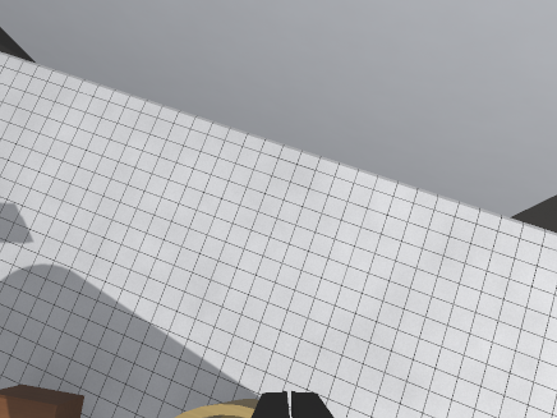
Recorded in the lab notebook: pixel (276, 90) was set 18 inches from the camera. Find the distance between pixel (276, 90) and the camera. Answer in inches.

18 inches.

